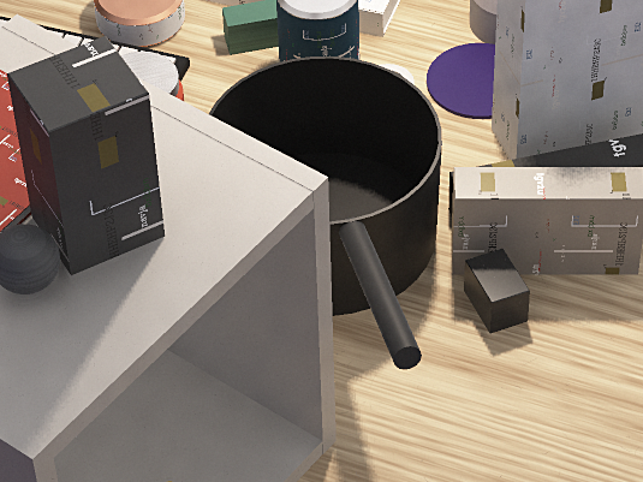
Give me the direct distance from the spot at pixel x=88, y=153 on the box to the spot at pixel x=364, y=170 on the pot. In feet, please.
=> 1.9 feet
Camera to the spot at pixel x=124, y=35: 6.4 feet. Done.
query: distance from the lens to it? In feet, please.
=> 6.4 feet
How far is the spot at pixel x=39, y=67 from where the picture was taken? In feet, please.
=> 4.4 feet
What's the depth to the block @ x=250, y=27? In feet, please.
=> 6.3 feet
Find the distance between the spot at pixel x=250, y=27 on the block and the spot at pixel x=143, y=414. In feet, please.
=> 1.4 feet
